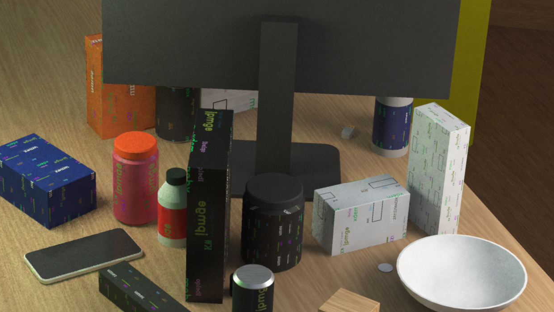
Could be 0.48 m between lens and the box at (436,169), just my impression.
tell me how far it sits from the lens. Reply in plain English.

The depth at the box at (436,169) is 2.08 m.

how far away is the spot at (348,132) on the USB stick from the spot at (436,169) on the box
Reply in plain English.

The spot at (436,169) on the box and the spot at (348,132) on the USB stick are 0.33 m apart.

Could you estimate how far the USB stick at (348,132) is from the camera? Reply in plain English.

The range from the camera to the USB stick at (348,132) is 2.39 m.

